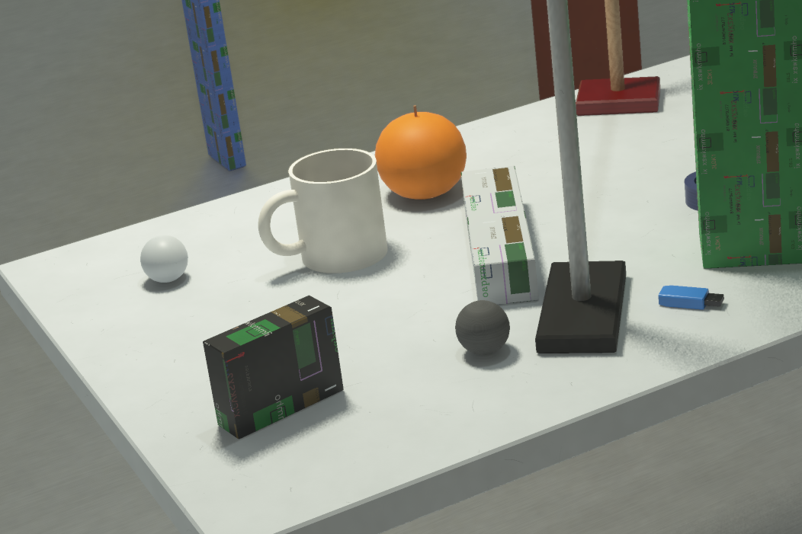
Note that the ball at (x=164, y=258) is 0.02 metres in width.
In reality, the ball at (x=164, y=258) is 0.02 metres wide.
